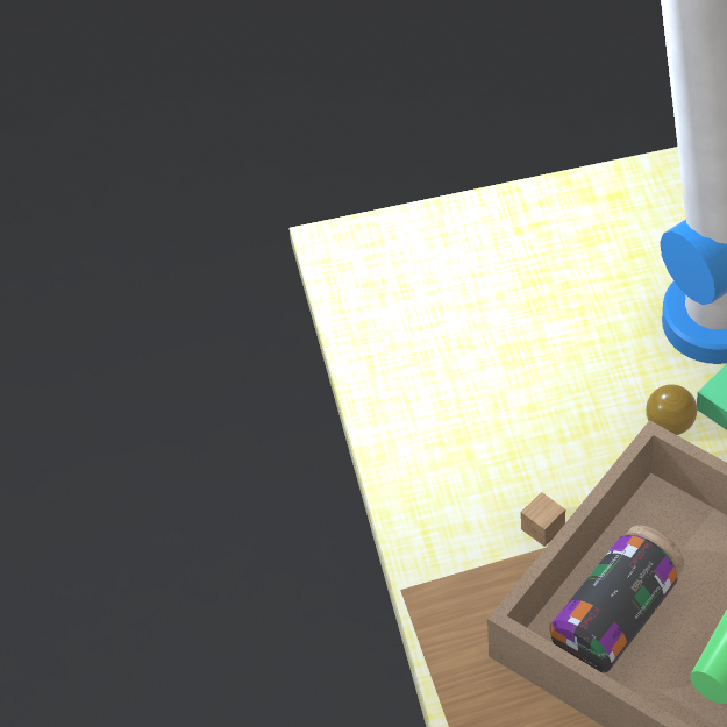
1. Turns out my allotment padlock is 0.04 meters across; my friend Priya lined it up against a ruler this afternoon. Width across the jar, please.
0.07 meters
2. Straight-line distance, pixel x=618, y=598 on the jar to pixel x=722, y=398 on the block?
0.31 meters
